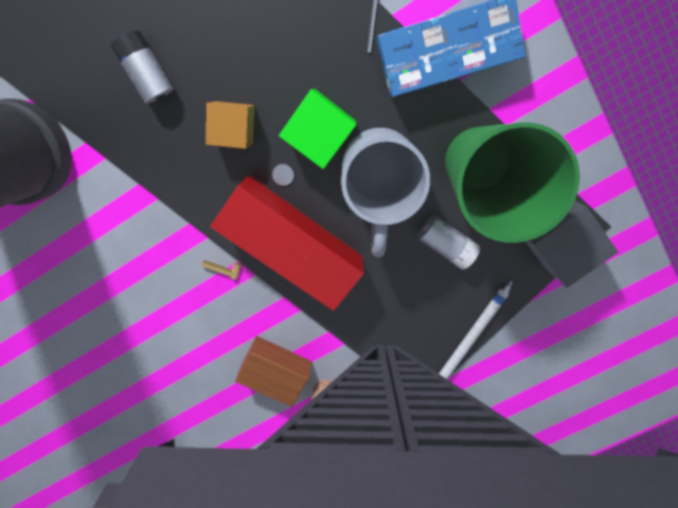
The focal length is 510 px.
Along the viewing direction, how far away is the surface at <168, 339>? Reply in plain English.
The depth is 51 cm.
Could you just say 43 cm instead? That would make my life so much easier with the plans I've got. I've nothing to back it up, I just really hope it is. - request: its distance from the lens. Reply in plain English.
Roughly 51 cm.
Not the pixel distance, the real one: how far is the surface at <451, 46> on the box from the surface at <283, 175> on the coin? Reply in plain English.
17 cm
